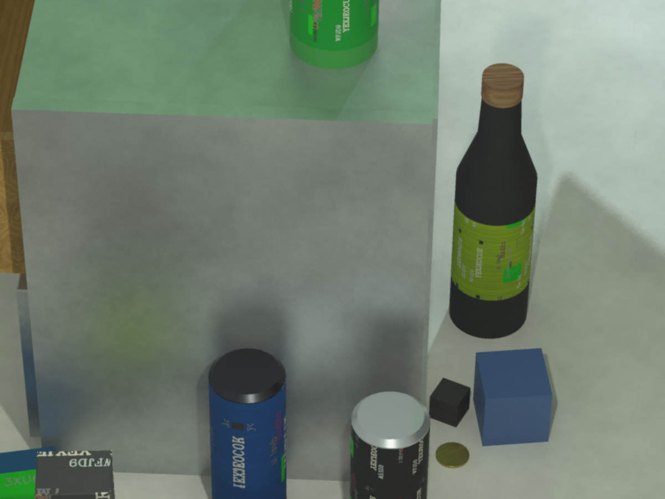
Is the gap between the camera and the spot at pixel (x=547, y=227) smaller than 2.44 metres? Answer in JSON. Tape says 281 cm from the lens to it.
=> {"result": false}
